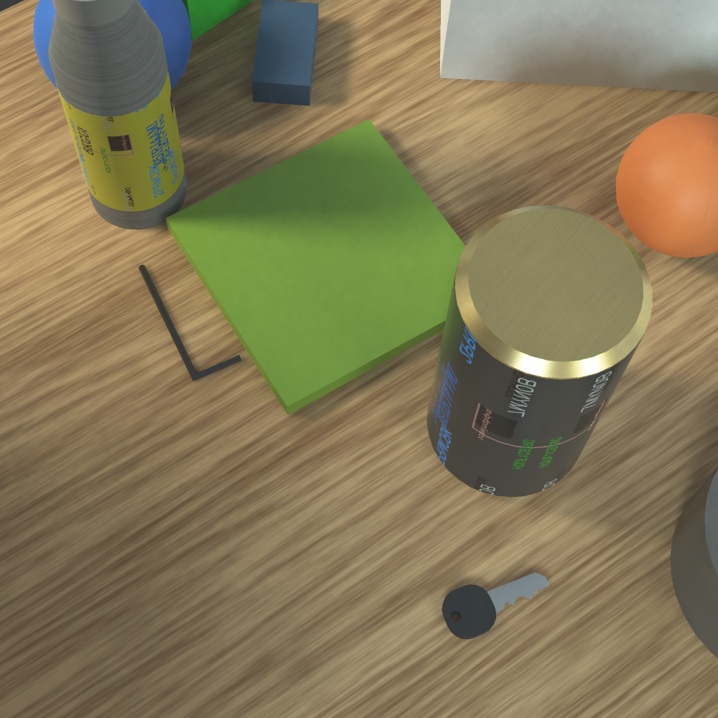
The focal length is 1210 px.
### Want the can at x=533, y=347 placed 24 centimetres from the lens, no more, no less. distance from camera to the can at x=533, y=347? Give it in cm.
38.9 centimetres

